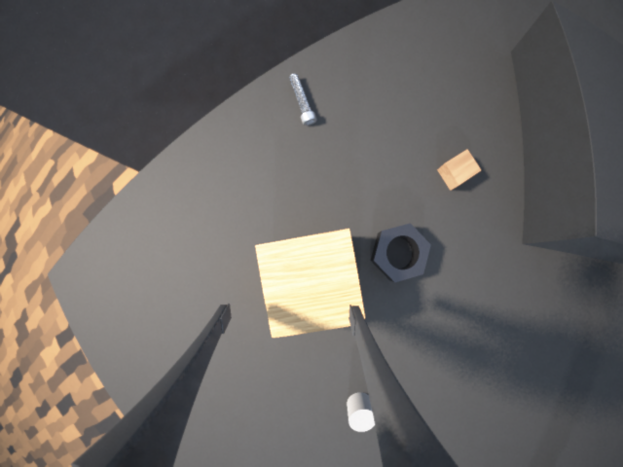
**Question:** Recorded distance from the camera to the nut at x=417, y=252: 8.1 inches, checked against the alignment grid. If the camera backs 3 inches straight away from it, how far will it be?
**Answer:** 11.1 inches

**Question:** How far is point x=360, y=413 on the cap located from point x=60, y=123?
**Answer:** 25.2 inches

